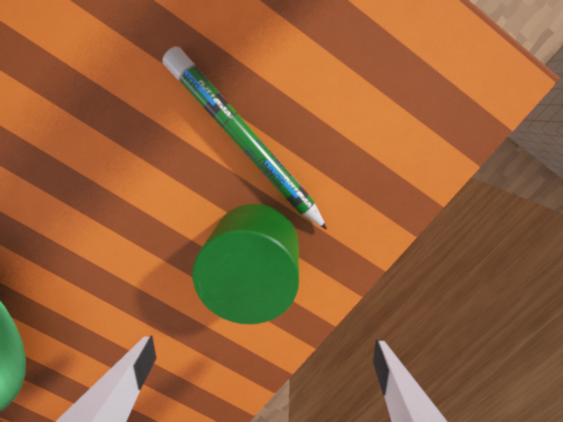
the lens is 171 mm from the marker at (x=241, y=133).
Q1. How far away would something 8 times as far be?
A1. 1368 mm

